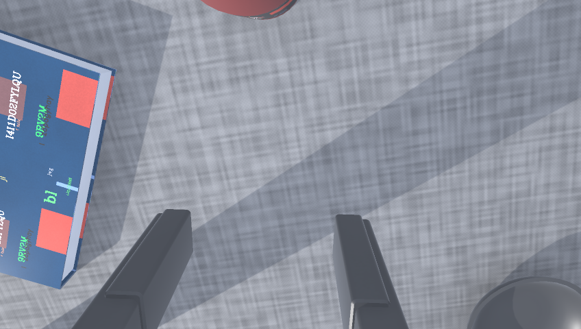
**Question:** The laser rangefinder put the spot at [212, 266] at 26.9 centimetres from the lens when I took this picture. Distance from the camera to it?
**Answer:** Based on your figure, 26.9 centimetres.

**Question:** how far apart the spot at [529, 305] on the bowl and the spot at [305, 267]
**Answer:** Straight line: 15.6 centimetres.

